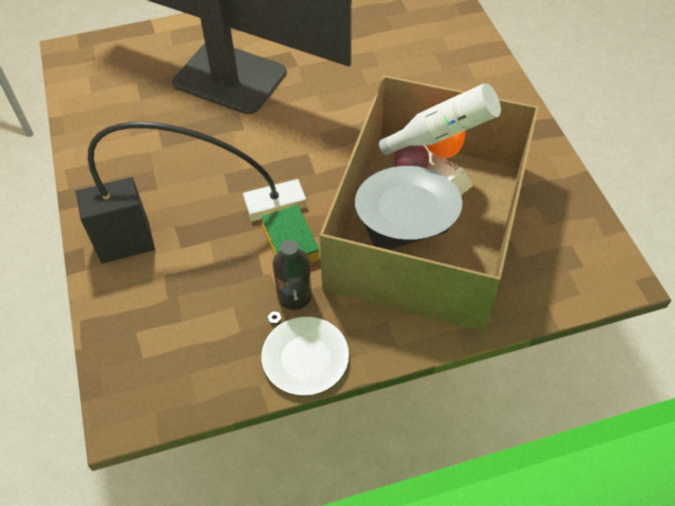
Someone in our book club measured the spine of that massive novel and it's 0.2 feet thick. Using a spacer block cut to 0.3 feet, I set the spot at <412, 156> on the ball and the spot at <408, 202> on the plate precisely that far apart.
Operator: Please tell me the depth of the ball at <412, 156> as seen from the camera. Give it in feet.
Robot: 4 feet
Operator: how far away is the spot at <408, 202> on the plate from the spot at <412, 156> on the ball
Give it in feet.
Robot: 0.3 feet
